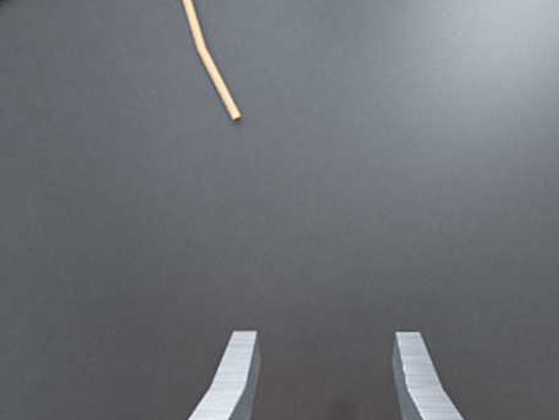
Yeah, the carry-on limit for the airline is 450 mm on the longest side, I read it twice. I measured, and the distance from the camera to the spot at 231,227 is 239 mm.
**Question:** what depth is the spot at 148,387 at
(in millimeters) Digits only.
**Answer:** 248

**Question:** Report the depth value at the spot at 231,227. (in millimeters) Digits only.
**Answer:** 239

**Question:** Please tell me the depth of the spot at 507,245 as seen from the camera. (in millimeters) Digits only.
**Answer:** 196

